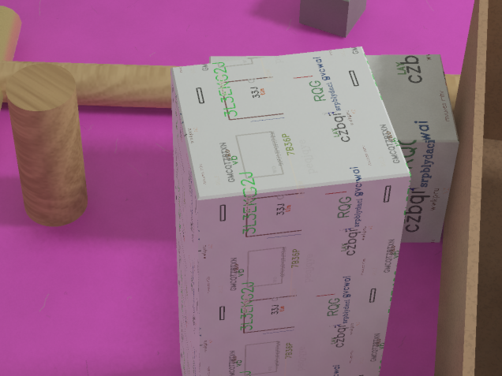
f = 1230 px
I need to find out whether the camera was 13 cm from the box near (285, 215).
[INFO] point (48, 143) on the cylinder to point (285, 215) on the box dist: 21.8 cm
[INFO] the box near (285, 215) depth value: 42.5 cm
